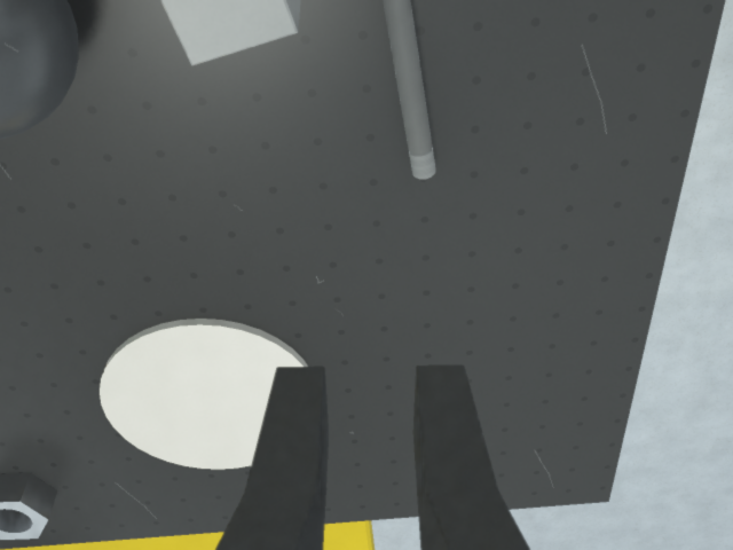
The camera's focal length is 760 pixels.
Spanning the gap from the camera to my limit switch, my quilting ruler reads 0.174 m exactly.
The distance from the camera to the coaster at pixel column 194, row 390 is 0.342 m.
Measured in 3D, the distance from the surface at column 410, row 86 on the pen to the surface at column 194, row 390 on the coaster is 0.174 m.
